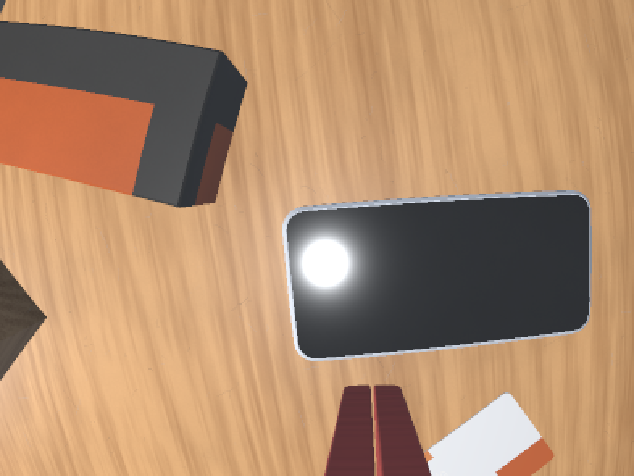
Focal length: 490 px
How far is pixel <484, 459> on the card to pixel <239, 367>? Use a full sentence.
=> The 3D distance between pixel <484, 459> on the card and pixel <239, 367> comes to 5.2 inches.
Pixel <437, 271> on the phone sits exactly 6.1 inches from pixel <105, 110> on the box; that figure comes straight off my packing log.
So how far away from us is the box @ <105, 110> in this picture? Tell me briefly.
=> Measured from the camera, the box @ <105, 110> is 6.5 inches away.
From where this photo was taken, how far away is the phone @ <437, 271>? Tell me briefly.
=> The camera is separated from the phone @ <437, 271> by 8.5 inches.
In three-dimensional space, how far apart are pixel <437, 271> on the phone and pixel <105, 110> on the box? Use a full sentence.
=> The vector from pixel <437, 271> on the phone to pixel <105, 110> on the box has a length of 6.1 inches.
